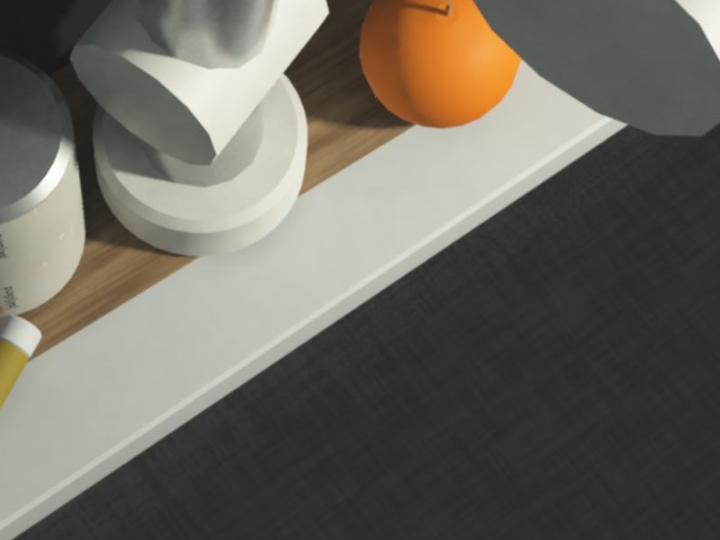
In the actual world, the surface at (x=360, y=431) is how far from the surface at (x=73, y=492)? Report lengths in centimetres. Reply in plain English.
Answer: My estimate is 82 cm.
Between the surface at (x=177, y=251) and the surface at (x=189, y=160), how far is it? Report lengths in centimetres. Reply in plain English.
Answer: ~9.5 cm
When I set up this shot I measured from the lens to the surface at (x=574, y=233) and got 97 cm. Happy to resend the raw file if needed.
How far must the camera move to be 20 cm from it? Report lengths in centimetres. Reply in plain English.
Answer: It works out to 77 cm.
